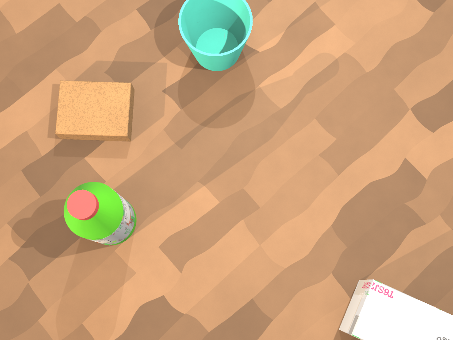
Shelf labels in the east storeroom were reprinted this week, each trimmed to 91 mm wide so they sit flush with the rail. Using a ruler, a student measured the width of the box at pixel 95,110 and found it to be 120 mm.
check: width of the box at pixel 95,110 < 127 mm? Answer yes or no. yes
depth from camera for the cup 1036 mm
